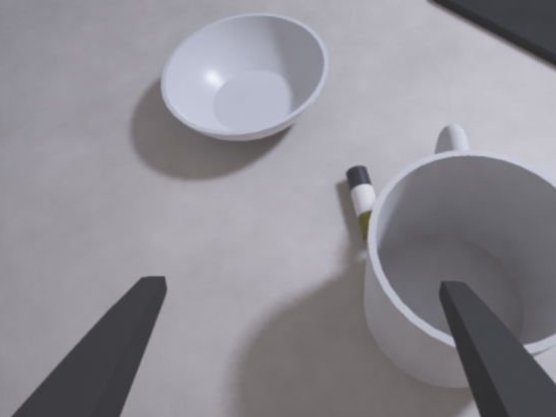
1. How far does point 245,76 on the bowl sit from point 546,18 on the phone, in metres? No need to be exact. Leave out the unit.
0.24
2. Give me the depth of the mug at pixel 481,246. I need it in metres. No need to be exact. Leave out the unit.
0.25
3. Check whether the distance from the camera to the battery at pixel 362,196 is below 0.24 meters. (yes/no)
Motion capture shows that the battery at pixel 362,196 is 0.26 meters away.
no
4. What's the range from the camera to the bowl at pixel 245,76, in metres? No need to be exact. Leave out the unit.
0.34
